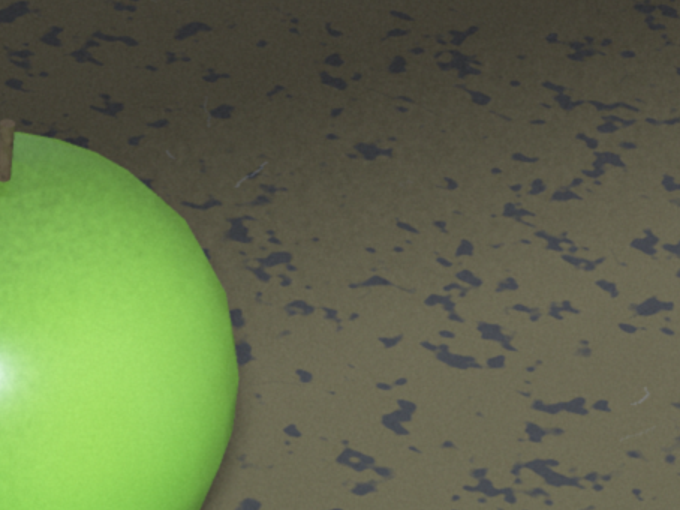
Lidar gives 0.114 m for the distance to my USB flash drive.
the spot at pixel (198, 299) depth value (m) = 0.717
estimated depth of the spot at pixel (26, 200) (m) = 0.709
